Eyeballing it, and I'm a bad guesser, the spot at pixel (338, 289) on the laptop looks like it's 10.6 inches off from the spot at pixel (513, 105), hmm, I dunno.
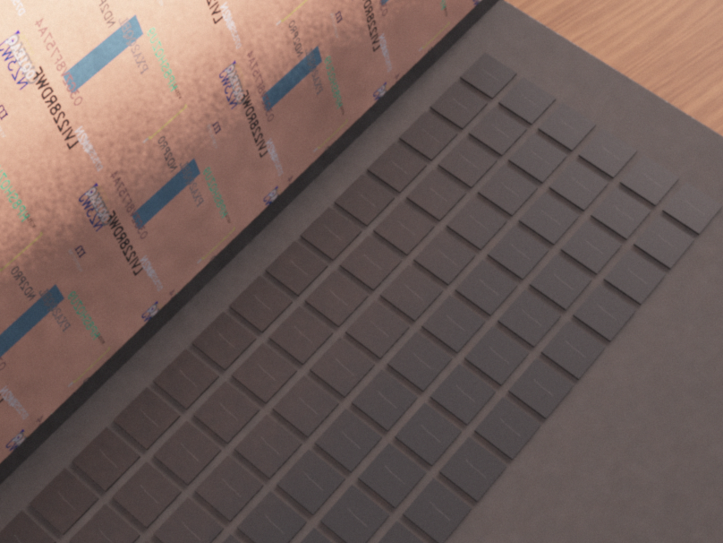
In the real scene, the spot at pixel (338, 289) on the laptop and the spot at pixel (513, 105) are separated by 4.2 inches, point to point.
